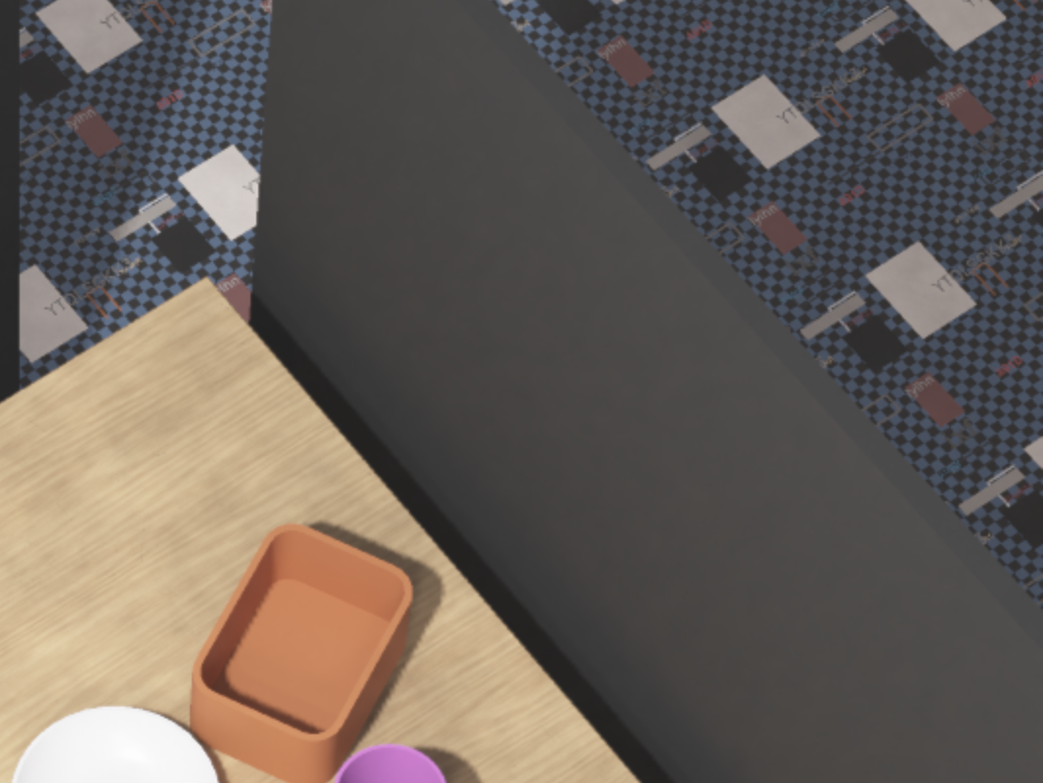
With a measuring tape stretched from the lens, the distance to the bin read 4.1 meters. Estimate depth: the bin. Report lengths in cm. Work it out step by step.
Distance from the camera = 410.0 cm, as given
Answer: 410.0 cm
